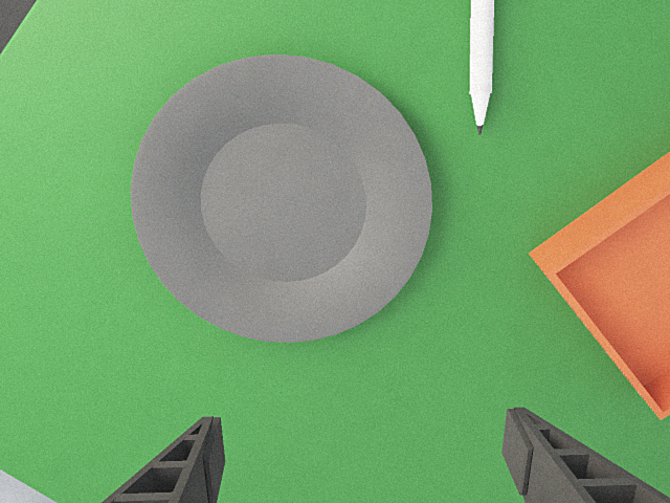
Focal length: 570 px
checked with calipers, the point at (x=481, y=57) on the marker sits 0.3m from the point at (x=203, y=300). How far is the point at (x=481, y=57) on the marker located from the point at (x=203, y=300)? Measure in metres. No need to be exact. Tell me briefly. Straight line: 0.3m.
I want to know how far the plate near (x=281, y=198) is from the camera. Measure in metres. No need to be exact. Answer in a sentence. The camera is 0.48m from the plate near (x=281, y=198).
